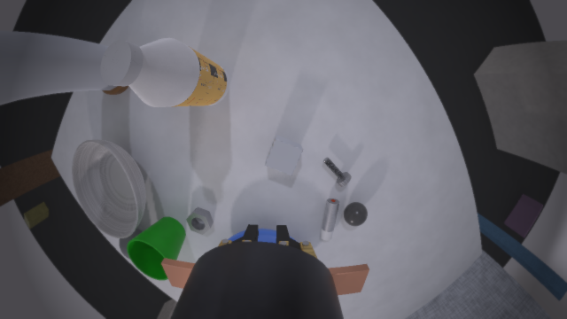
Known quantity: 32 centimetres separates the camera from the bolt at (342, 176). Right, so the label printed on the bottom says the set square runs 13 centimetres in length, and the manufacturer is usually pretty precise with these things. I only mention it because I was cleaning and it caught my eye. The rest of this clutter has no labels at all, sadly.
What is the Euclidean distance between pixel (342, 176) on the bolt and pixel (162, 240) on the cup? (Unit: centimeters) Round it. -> 32
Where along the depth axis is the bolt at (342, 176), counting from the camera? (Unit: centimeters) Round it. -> 32
